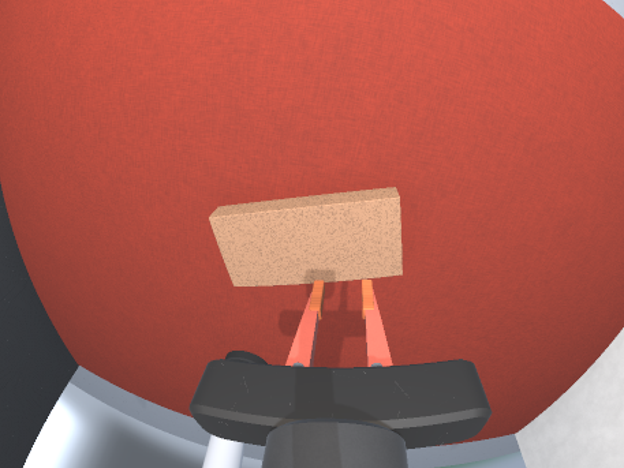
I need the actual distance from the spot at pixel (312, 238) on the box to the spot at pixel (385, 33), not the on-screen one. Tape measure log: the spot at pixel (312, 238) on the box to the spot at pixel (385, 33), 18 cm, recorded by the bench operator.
I get 18 cm.

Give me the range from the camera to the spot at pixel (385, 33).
That's 18 cm.

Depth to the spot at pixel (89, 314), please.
42 cm from the camera.

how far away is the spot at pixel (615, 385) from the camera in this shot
The camera is 30 cm from the spot at pixel (615, 385).

